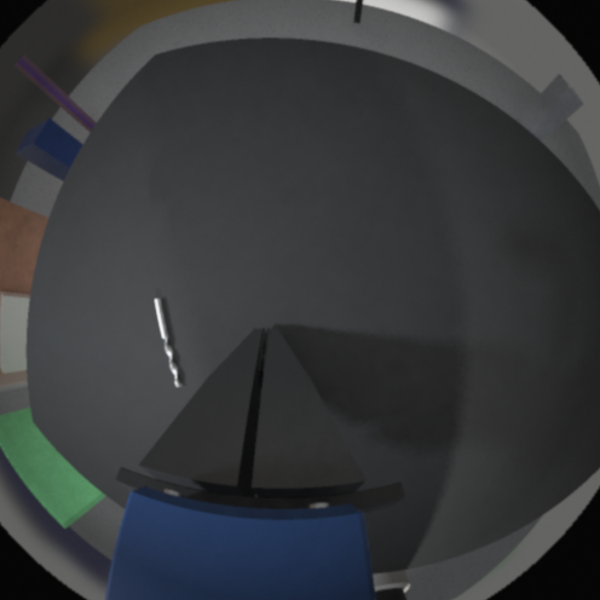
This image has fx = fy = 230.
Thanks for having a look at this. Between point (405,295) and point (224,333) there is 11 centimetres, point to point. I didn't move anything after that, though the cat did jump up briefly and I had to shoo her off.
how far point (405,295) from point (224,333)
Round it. The stated value is 11 centimetres.
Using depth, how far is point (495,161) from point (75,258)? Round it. I get 40 centimetres.
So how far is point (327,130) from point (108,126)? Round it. Straight line: 25 centimetres.
